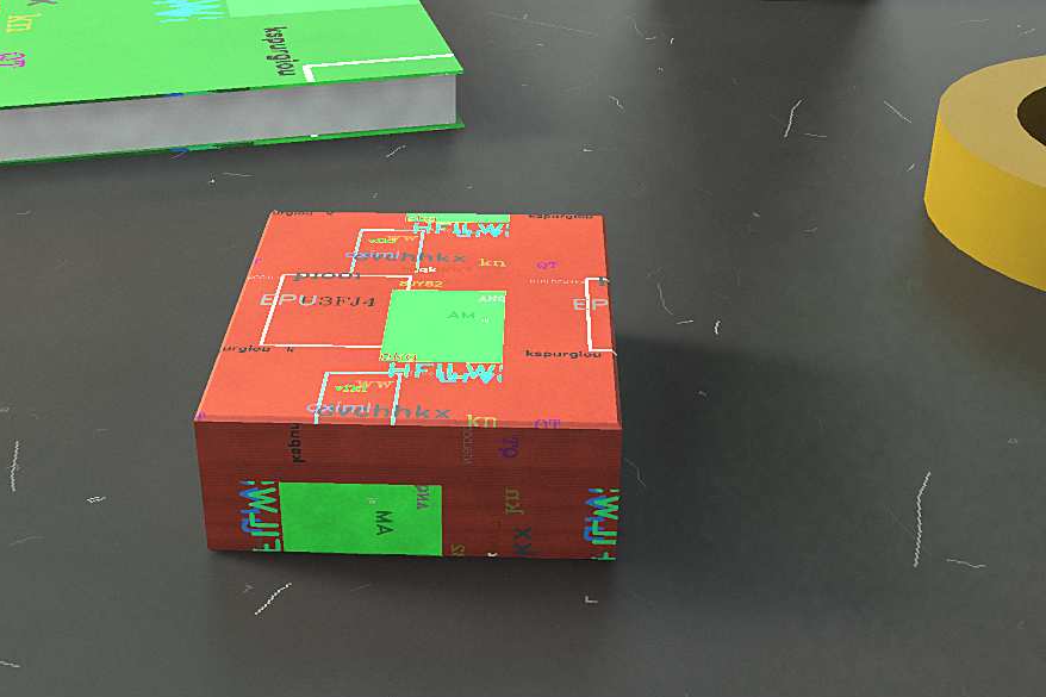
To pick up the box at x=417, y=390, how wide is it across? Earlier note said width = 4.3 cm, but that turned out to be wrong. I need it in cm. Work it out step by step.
Depth ≈ 26.6 cm
Endpoints: (210, 379), (618, 388)
Span in pixels = √((618 - 210)² + (388 - 379)²) = 408 px
Focal length ≈ 1550 px
True span = depth · span in pixels / focal length = 26.6 · 408 / 1550 = 7.0 cm
